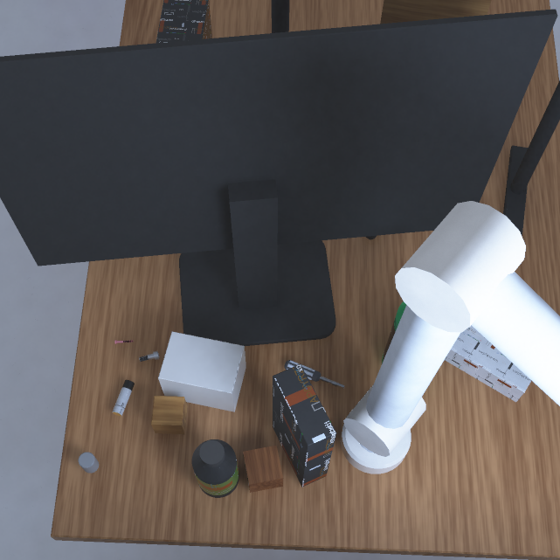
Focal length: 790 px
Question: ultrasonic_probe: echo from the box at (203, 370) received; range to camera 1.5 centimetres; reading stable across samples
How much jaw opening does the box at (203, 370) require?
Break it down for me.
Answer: 1.5 centimetres can't be right, so I'll go by the picture.
Depth ≈ 104.3 cm
Edges: (163, 362), (242, 379)
Span in pixels = √((242 - 163)² + (379 - 362)²) = 81 px
Physical span = depth × span in pixels / focal length = 104.3 × 81 / 790 = 10.7 cm
